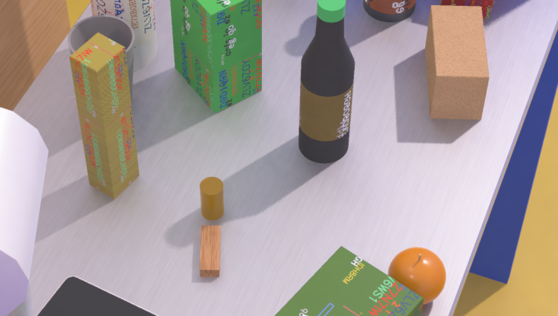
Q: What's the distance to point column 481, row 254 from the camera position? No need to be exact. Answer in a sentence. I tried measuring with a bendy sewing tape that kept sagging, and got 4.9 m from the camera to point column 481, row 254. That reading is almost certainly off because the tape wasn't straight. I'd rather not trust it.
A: Point column 481, row 254 is at a depth of 2.3 m.
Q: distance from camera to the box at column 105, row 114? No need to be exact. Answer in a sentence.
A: In camera coordinates, the box at column 105, row 114 has a depth of 1.4 m.
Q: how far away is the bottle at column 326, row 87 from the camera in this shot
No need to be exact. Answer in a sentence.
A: The depth of the bottle at column 326, row 87 is 1.4 m.
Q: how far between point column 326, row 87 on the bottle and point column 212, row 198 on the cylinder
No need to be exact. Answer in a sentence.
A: Going straight from point column 326, row 87 on the bottle to point column 212, row 198 on the cylinder covers 0.2 m.
